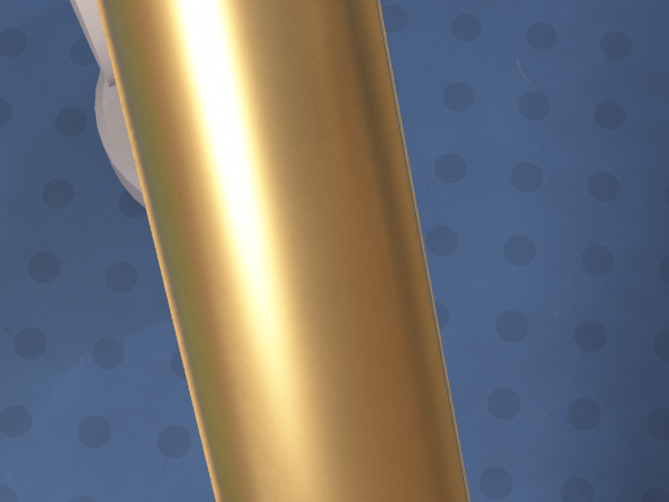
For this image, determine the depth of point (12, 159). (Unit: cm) 71.5cm
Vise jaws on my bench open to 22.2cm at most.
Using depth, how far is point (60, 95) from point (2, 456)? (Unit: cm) 16.9cm
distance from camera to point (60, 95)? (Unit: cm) 72.4cm
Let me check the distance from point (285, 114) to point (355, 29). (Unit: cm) 2.4cm
